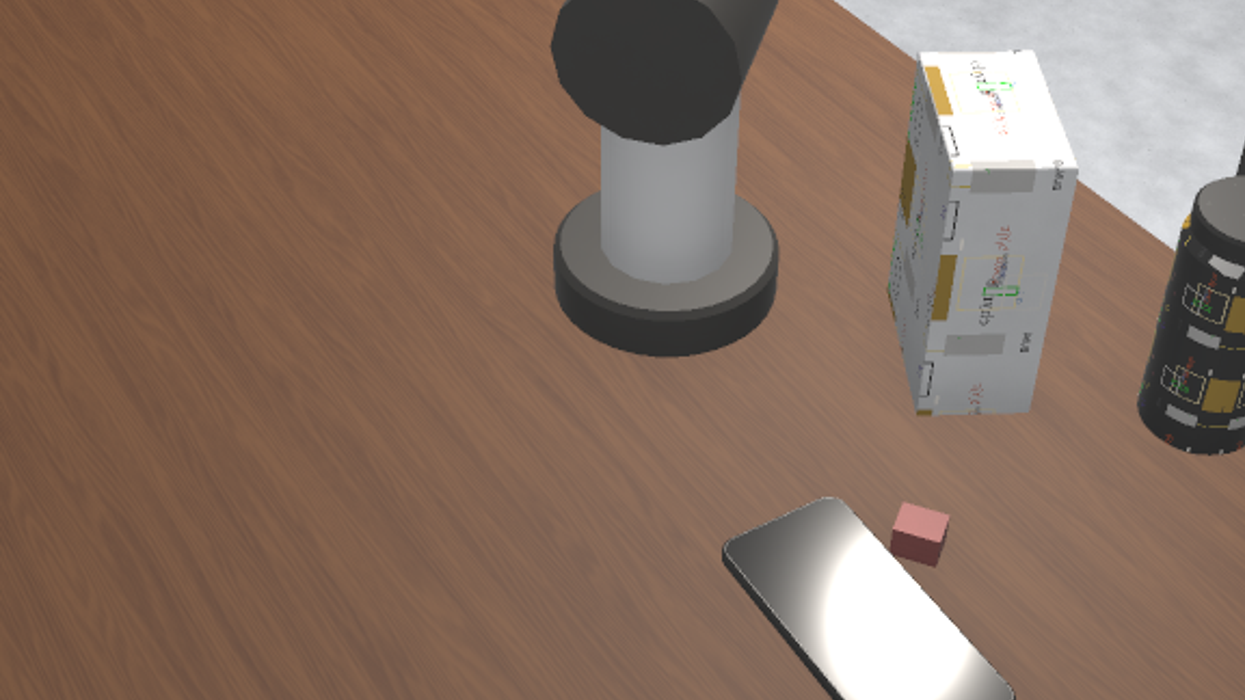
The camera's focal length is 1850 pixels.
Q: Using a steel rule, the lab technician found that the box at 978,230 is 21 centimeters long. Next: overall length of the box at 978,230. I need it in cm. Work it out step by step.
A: Physical size = 21.0 cm (from the question)
So the length is 21.0 cm.
